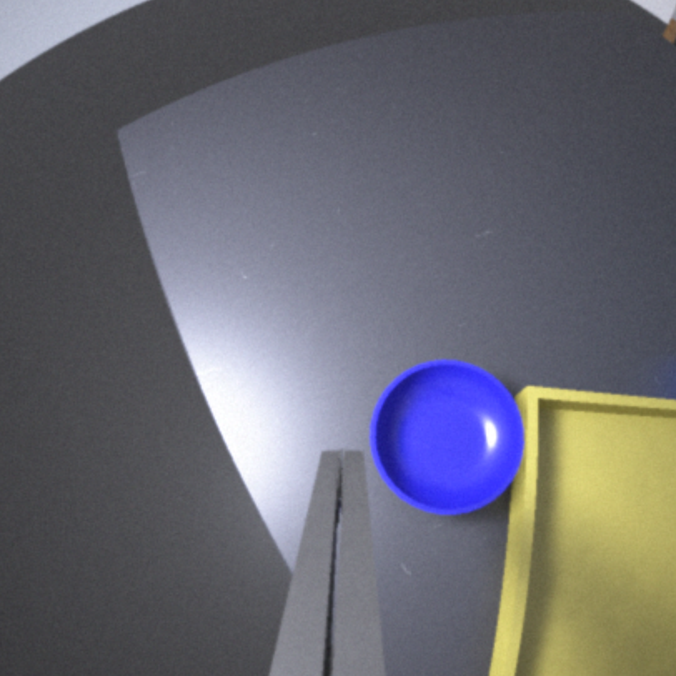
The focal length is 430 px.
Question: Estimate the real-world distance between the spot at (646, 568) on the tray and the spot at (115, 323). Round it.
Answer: 157 centimeters

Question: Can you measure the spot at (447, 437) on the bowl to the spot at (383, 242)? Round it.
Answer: 16 centimeters

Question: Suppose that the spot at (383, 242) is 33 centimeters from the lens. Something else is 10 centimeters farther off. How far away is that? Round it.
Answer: 43 centimeters

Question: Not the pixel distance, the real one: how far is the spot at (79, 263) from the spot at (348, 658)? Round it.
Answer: 185 centimeters

